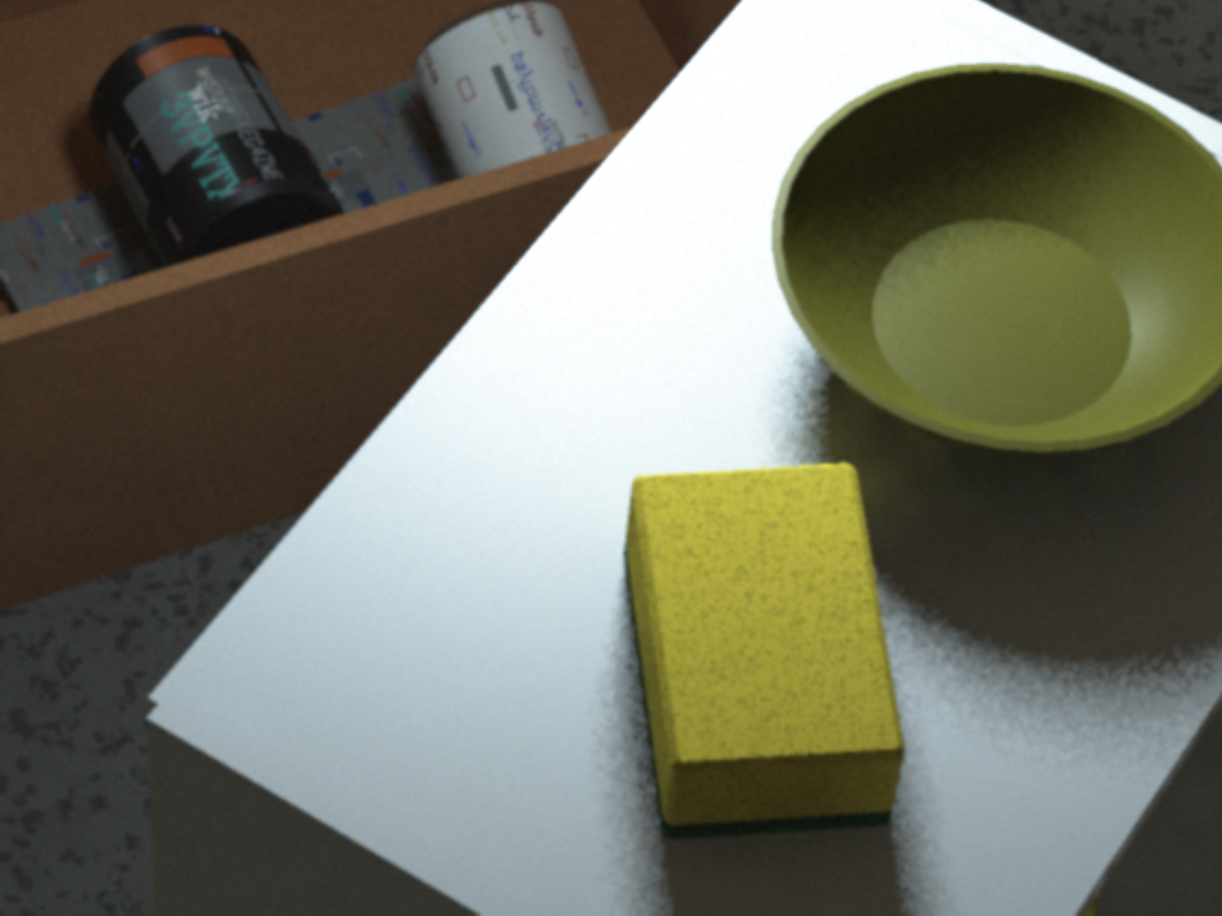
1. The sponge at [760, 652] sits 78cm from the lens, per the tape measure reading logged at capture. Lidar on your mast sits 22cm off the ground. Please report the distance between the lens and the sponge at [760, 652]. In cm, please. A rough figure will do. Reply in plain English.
The z-distance from the camera to the sponge at [760, 652] is 78cm.
